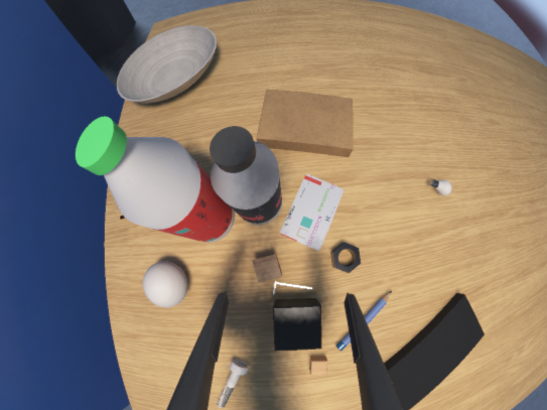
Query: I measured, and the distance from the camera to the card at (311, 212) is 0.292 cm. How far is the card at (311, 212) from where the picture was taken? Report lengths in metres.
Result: About 0.292 m, going by the photo. Is 0.292 cm a typo?
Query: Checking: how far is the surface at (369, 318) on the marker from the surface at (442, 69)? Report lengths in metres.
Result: 0.498 m
